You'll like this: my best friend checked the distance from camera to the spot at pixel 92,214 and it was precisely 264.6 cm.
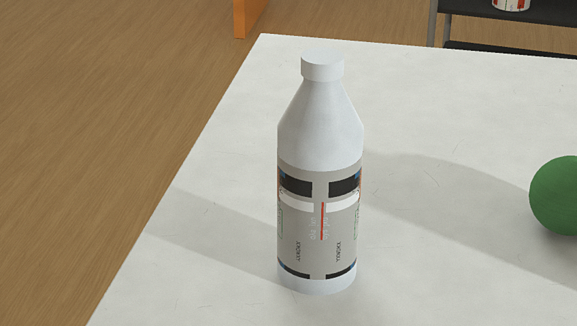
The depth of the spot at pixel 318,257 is 81.8 cm.
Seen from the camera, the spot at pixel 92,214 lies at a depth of 264.6 cm.
